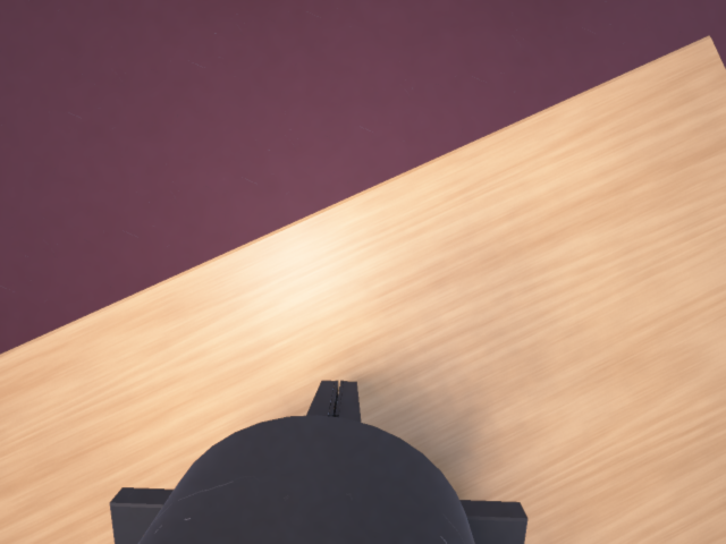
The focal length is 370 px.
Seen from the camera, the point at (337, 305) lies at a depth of 203 mm.
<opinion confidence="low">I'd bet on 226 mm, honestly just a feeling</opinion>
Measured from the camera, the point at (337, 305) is 203 mm away.
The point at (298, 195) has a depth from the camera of 910 mm.
